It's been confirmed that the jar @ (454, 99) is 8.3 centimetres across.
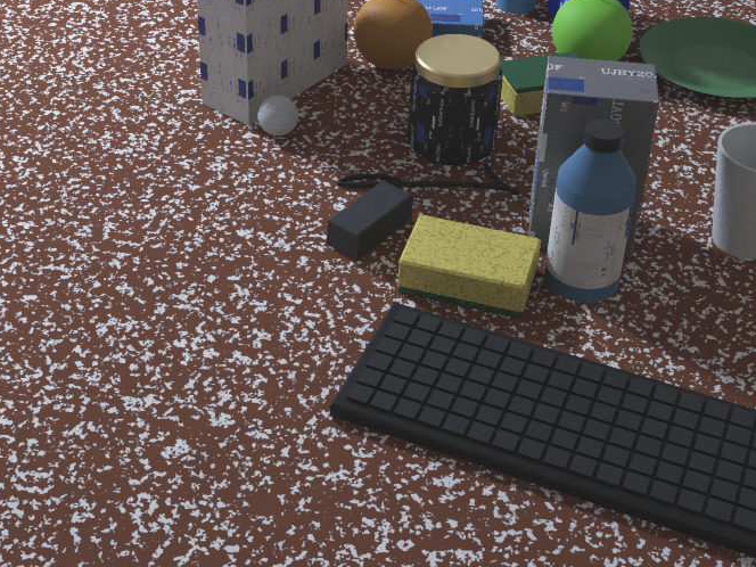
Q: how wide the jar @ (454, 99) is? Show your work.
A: Physical size = 8.3 cm, as given
Answer: 8.3 cm
